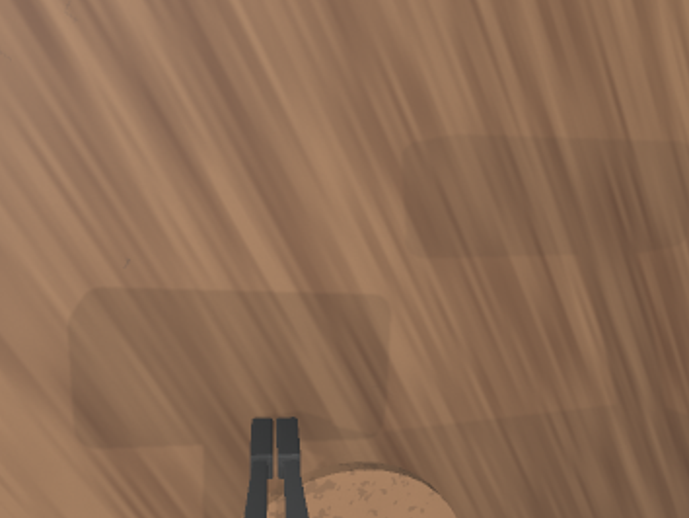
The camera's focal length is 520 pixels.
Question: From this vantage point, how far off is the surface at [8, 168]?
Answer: 11 cm or so.

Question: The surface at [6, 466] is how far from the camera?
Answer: It's about 12.5 cm away.

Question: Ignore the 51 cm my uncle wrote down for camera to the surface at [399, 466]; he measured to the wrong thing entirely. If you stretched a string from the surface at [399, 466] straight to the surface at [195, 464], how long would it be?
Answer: About 6.4 cm apart.

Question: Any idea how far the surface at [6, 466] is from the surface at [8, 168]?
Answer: Around 7.6 cm, point to point.

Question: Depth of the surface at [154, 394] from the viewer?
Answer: 13.4 cm from the camera.

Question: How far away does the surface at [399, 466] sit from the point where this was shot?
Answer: Roughly 16.7 cm from the viewpoint.

